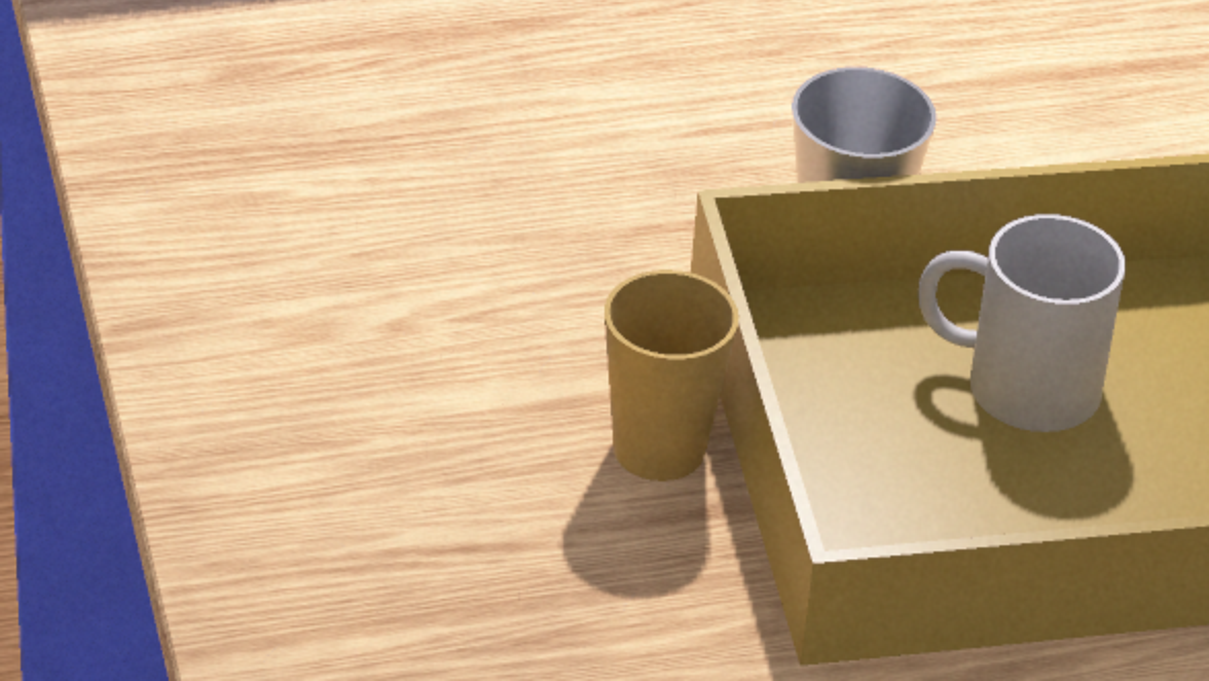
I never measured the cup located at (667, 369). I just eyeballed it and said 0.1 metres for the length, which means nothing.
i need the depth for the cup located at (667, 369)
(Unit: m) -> ~2.18 metres
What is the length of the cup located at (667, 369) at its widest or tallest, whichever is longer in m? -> ~0.11 metres
